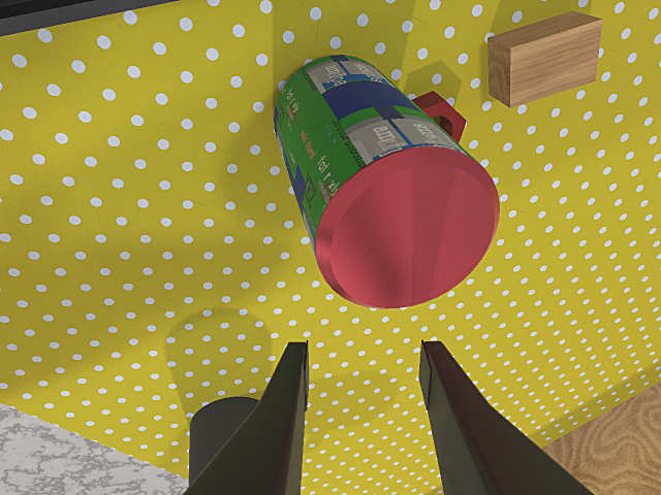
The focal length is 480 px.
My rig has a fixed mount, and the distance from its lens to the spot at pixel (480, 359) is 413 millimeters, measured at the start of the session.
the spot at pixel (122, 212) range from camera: 263 millimeters
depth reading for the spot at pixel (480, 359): 413 millimeters
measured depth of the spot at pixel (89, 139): 237 millimeters
